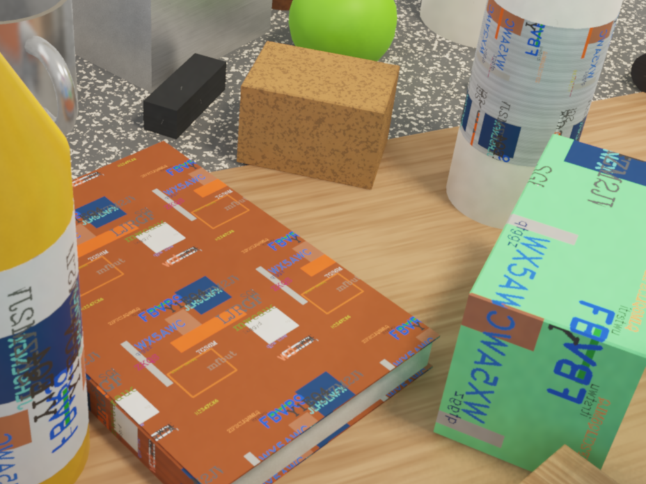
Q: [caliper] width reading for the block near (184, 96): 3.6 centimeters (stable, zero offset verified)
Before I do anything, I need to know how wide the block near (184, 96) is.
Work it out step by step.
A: Actual span ≈ 3.6 cm, as given
So the width is 3.6 cm.
